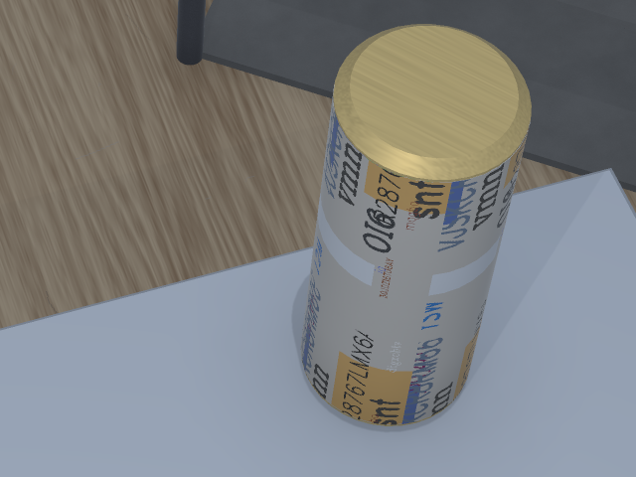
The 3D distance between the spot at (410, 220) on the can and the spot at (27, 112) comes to 1041 millimeters.
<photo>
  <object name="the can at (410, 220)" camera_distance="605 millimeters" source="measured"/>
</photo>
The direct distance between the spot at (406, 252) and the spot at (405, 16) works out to 1082 millimeters.
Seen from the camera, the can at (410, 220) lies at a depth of 605 millimeters.
